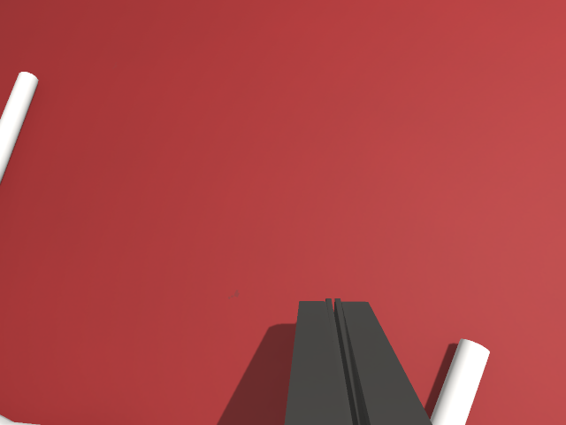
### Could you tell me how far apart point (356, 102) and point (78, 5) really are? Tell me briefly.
Just about 5.5 inches.

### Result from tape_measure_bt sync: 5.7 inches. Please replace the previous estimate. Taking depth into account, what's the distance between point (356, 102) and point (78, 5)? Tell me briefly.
Straight line: 5.7 inches.

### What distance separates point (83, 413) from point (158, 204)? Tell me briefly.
Straight line: 2.5 inches.

